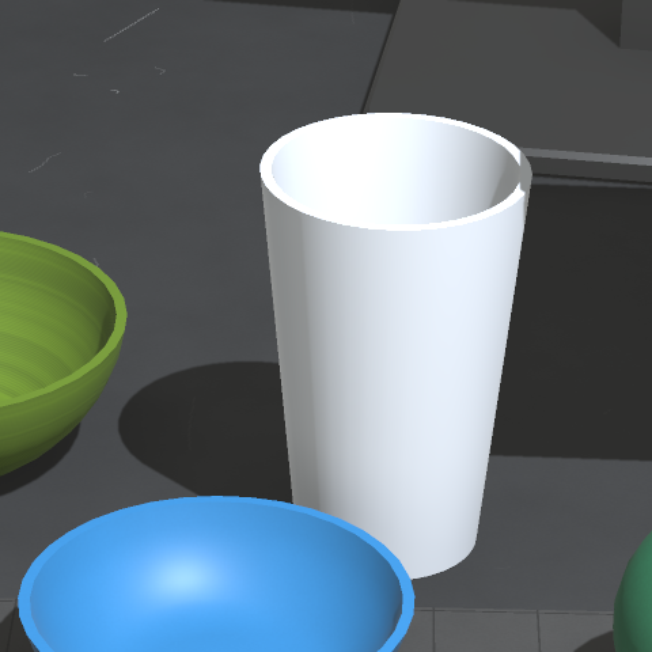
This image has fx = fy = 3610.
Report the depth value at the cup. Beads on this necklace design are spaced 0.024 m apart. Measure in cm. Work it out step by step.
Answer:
Real span ≈ 11.1 cm
Edge pixels: (342, 519), (404, 113)
Span in pixels = sqrt((404 - 342)^2 + (519 - 113)^2) = 411 px
Depth = focal length * real span / span in pixels = 3610 * 11.1 / 411 = 97.5 cm
